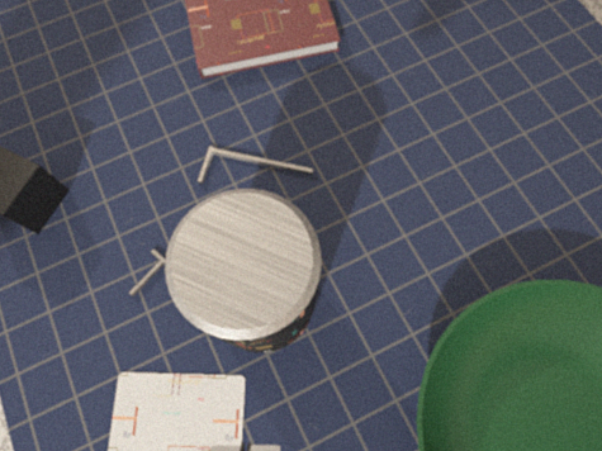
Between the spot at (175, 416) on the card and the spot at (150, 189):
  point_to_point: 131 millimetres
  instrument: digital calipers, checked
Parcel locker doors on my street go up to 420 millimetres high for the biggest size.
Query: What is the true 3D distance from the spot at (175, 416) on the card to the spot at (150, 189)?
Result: 131 millimetres
